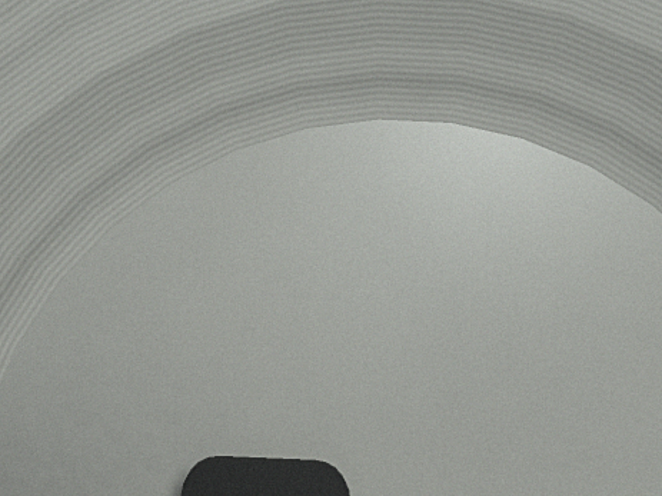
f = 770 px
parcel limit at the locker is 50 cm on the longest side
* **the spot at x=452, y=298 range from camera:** 12.9 cm
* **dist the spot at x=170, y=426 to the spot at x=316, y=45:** 6.7 cm
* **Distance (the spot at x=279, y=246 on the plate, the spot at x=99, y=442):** 4.3 cm
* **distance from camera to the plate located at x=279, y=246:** 12.7 cm
